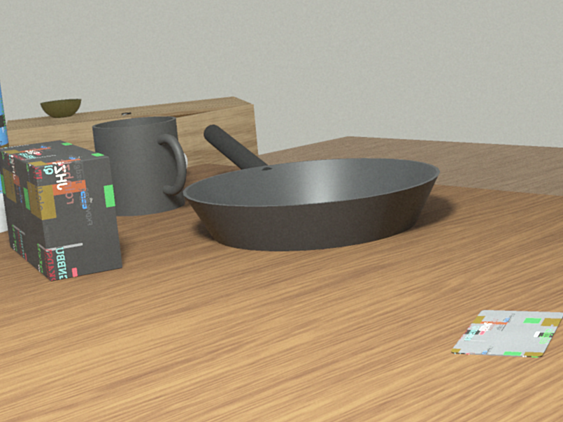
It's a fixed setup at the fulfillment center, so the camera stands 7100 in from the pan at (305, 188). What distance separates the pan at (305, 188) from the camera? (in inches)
That 7100 in doesn't fit this picture. I'd estimate 44.7 in.
